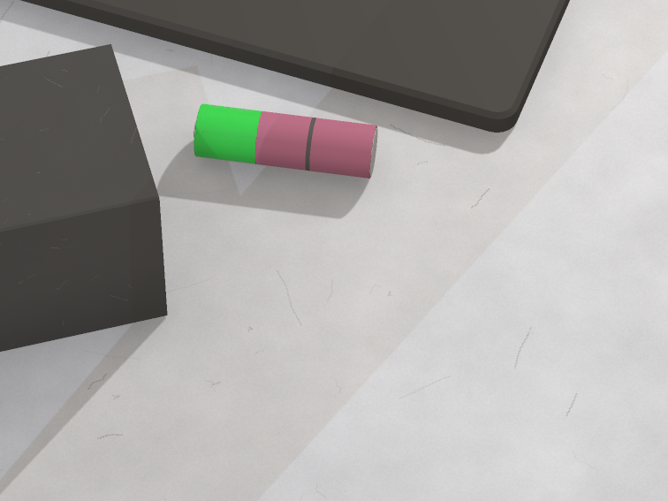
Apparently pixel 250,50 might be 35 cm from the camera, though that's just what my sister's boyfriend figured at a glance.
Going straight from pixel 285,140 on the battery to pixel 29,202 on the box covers 12.9 cm.
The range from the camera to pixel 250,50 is 112.9 cm.
